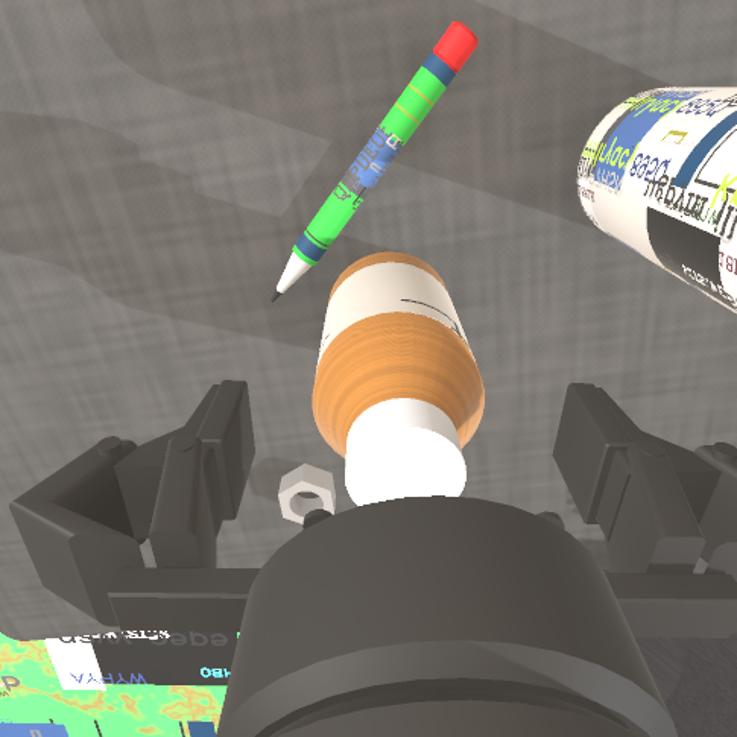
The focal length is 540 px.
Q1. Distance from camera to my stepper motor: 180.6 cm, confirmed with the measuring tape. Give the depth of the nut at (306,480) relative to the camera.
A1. Approx. 25.6 cm

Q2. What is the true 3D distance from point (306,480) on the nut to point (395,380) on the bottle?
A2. Approx. 13.1 cm

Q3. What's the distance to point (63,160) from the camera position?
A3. Approx. 20 cm

